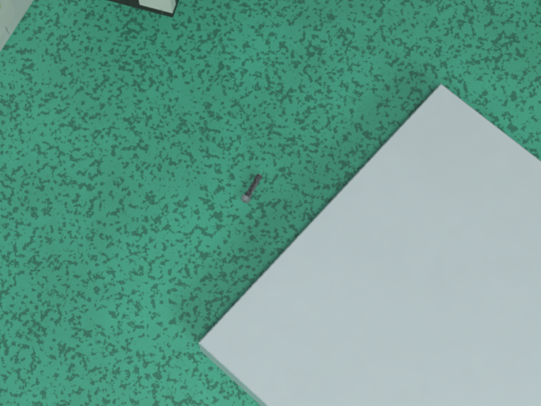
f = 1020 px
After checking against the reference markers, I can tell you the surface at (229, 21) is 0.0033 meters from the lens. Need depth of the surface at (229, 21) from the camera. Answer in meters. About 0.679 meters, going by the photo. Is 0.0033 meters a typo?
